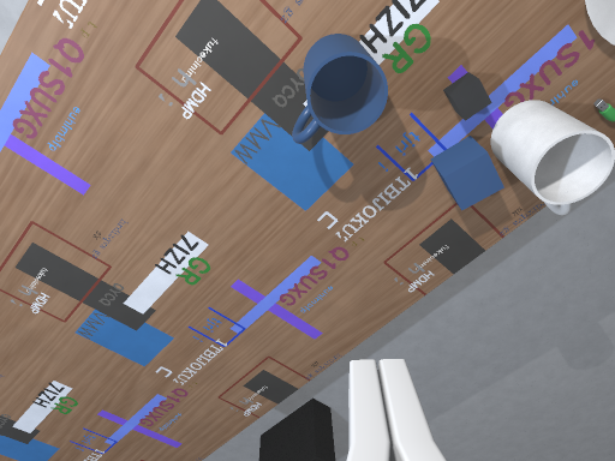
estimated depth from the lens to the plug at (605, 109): 46 cm.
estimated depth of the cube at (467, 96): 43 cm.
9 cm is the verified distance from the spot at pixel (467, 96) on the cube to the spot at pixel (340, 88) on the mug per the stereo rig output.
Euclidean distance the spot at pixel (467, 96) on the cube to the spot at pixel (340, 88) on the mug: 9 cm.
